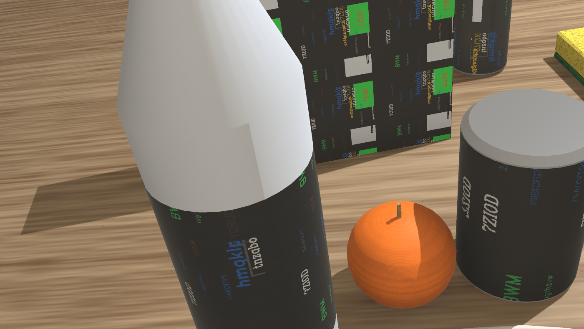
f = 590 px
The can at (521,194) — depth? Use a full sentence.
The z-distance from the camera to the can at (521,194) is 30.4 centimeters.
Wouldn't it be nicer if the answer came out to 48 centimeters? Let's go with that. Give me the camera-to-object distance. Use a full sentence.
The can at (521,194) is at a depth of 30.4 centimeters.
